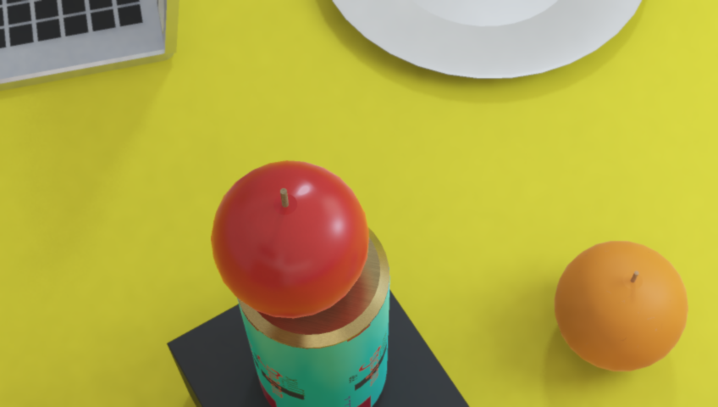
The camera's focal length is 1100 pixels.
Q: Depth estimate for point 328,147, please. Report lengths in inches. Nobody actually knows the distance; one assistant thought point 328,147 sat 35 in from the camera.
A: 28.9
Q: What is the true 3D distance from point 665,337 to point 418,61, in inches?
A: 10
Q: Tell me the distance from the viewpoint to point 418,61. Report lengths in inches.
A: 29.5
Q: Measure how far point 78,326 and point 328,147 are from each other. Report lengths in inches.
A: 7.8
